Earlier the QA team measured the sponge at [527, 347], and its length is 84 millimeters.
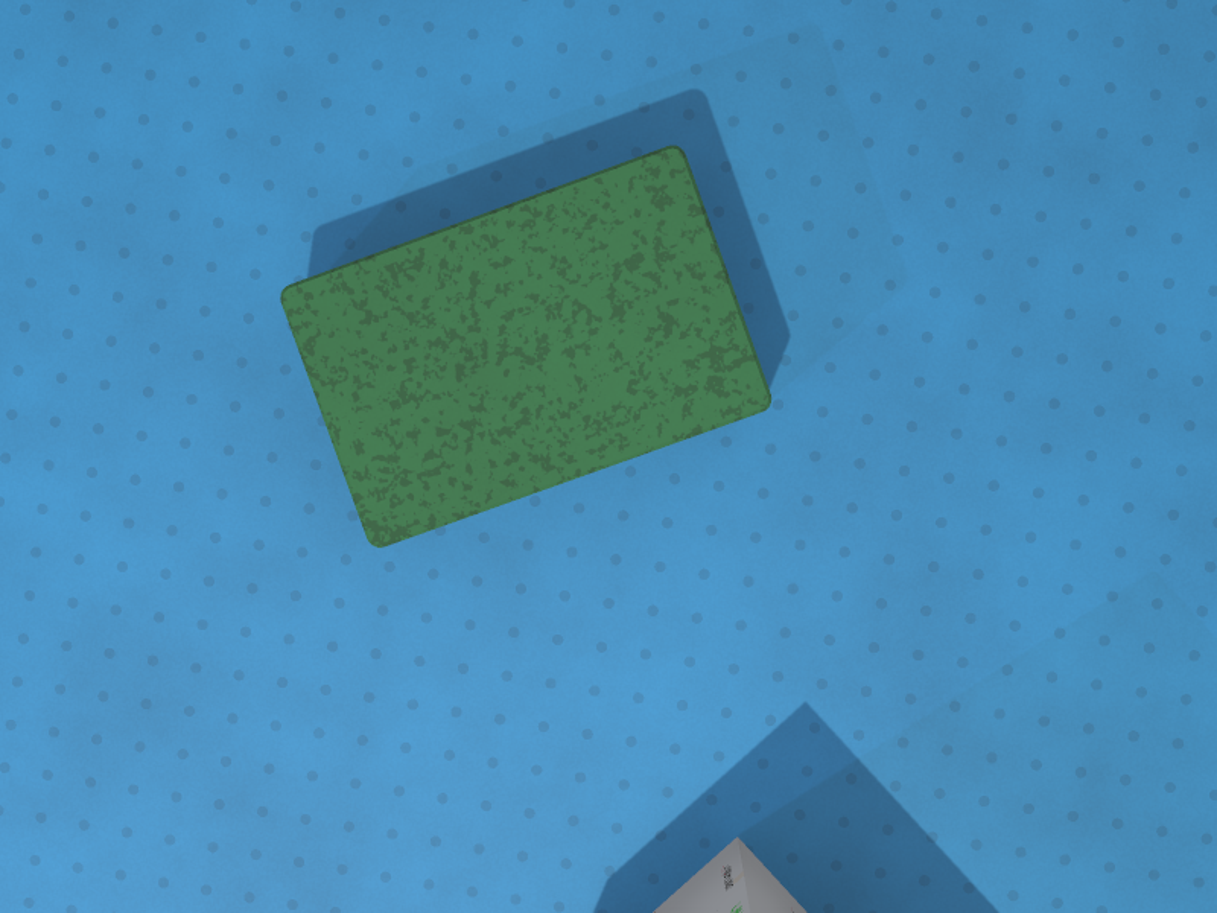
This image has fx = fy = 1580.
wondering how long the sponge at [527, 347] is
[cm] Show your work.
Physical size ≈ 8.4 cm (your figure)
There's nothing to calculate: the length is 8.4 cm.
